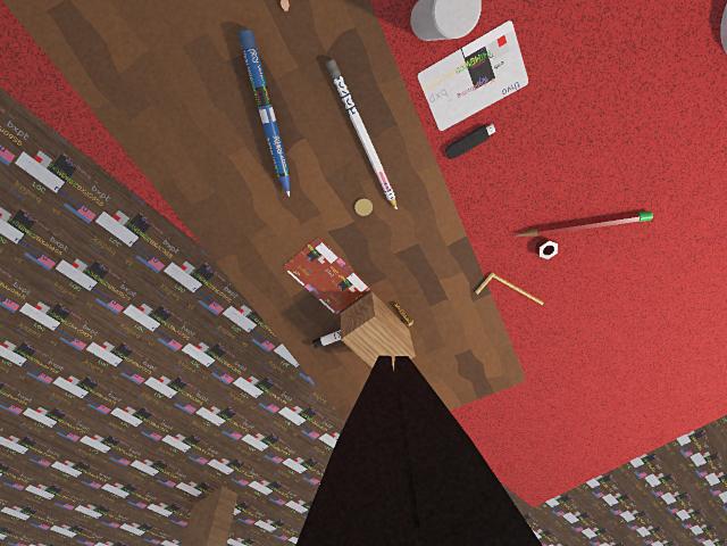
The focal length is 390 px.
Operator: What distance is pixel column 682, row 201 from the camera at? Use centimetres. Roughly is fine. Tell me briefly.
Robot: Somewhere near 41 cm.
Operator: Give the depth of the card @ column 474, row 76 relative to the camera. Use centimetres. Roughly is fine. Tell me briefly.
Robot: About 34 cm.
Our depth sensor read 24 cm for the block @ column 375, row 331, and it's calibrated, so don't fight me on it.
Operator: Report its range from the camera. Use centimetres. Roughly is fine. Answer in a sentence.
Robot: The camera is 24 cm from the block @ column 375, row 331.
